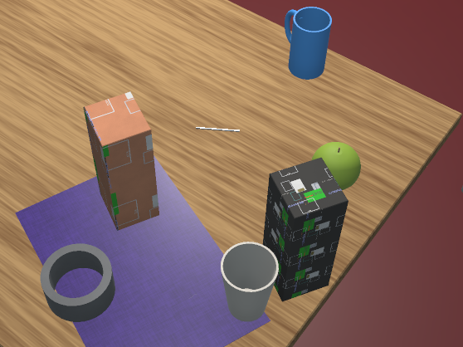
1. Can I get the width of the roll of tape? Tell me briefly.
Somewhere near 9.6 centimetres.
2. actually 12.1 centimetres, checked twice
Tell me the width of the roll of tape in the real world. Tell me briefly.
You said it's 12.1 centimetres.
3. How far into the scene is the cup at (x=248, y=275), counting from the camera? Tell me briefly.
It's 135.8 centimetres away.
